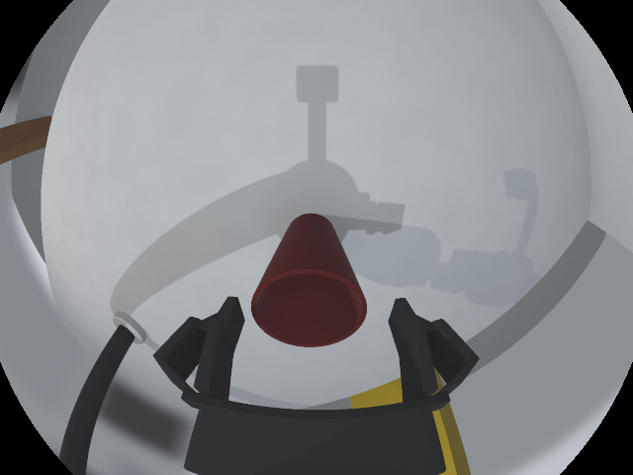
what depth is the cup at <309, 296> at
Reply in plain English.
About 17.3 centimeters from the camera.
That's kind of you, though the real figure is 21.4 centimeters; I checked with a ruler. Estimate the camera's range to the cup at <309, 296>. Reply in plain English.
I'll go with the given 21.4 centimeters.
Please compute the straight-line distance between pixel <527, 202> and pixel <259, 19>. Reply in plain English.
Straight line: 48.1 centimeters.
